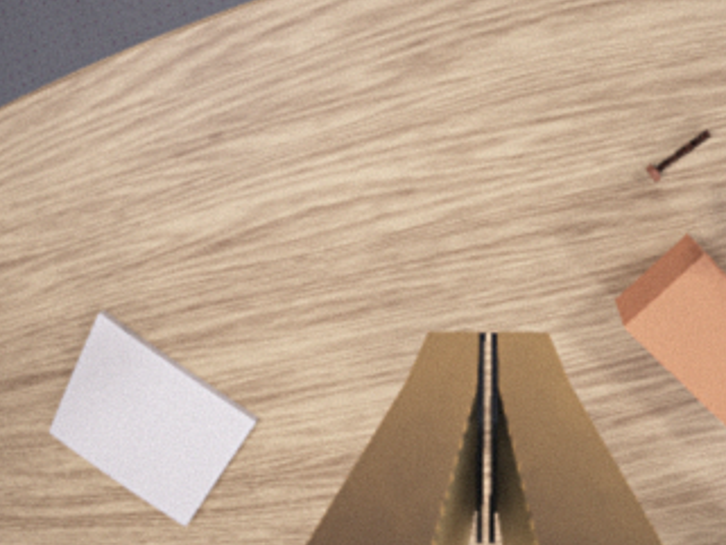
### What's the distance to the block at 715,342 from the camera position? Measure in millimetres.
Around 236 millimetres.

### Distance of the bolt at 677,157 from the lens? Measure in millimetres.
235 millimetres, roughly.

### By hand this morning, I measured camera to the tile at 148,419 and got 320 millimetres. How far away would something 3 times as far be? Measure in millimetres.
It works out to 960 millimetres.

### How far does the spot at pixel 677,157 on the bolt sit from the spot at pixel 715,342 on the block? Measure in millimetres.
I get 70 millimetres.

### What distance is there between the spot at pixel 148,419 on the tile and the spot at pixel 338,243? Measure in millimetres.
It comes to 131 millimetres.

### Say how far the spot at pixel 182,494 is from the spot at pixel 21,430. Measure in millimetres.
I get 99 millimetres.

